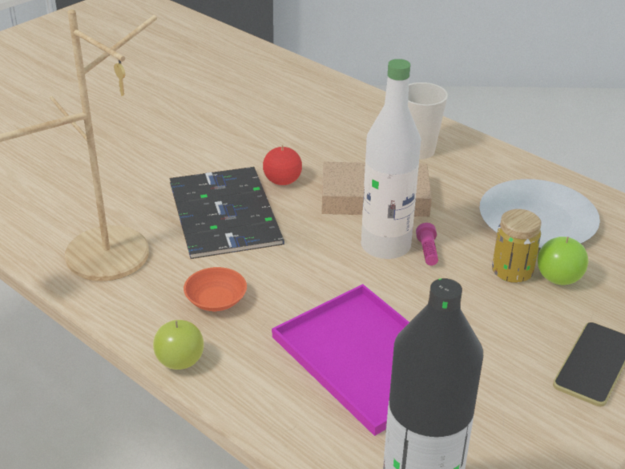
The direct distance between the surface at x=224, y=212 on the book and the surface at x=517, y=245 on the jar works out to 0.455 metres.
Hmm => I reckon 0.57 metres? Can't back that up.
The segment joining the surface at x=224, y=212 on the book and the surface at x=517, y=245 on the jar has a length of 0.455 metres.
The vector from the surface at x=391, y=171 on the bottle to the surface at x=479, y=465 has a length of 0.425 metres.
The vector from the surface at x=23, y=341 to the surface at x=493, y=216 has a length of 1.584 metres.
